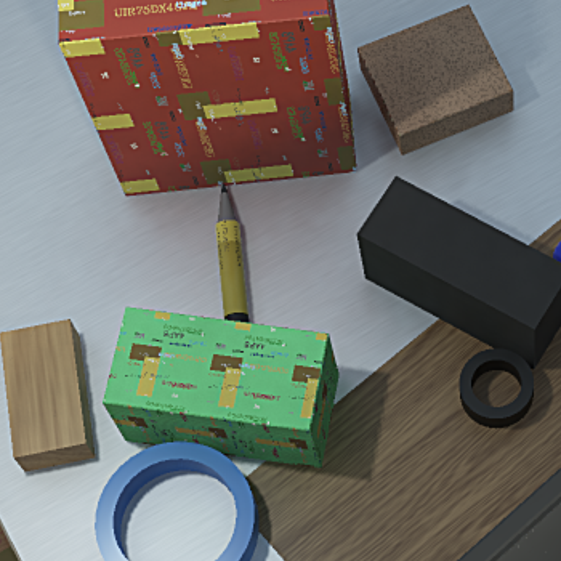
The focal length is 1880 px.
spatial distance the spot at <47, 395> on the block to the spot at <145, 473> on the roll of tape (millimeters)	80
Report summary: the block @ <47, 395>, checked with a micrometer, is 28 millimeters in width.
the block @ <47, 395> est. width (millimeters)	28
